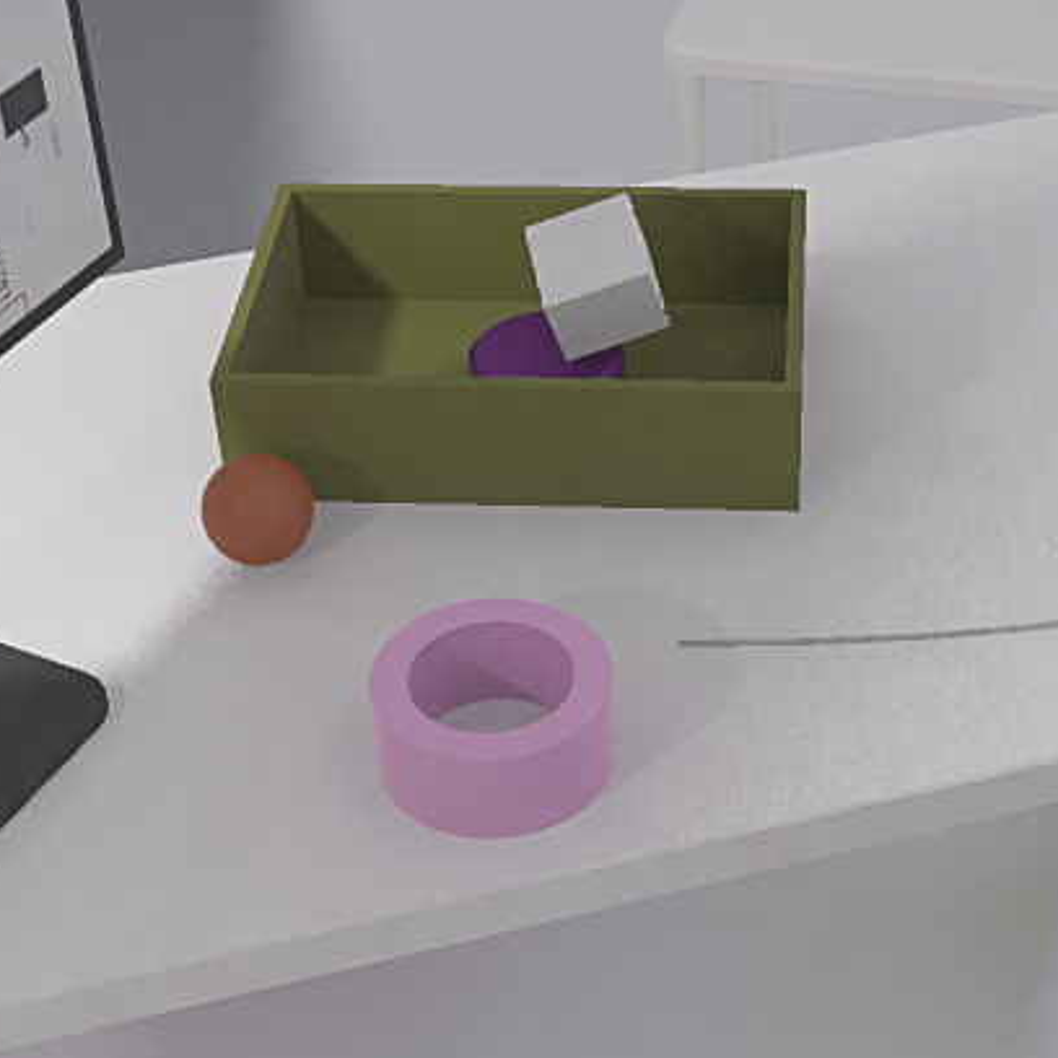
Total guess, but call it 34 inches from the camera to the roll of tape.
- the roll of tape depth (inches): 41
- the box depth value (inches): 50
